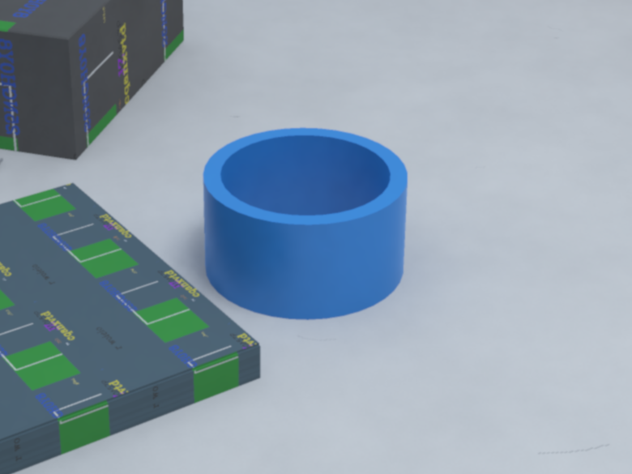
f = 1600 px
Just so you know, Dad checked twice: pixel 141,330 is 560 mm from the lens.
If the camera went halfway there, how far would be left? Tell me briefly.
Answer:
Going by the figure you gave, it's 280 mm.
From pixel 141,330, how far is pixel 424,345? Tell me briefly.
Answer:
It comes to 102 mm.
